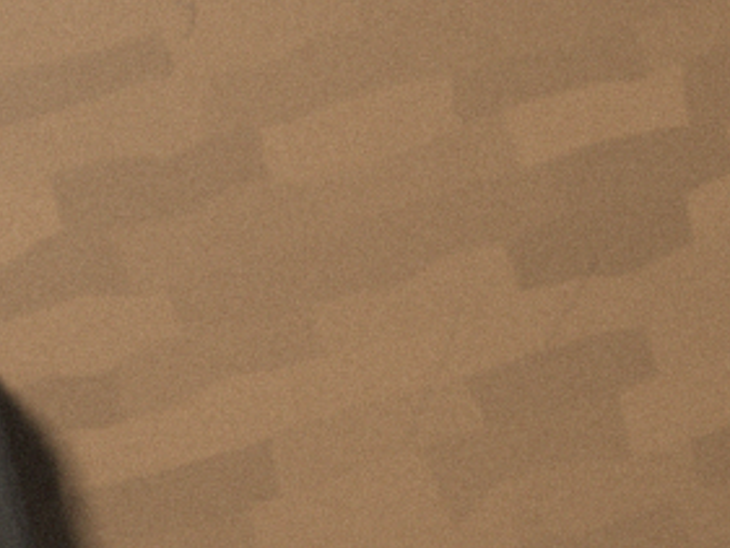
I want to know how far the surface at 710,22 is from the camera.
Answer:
Roughly 219 mm from the viewpoint.
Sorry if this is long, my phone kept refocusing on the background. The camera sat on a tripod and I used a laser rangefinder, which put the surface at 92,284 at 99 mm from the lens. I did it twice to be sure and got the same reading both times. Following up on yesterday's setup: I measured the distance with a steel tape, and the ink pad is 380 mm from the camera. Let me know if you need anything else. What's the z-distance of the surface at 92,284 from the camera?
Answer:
It's 99 mm, as stated.
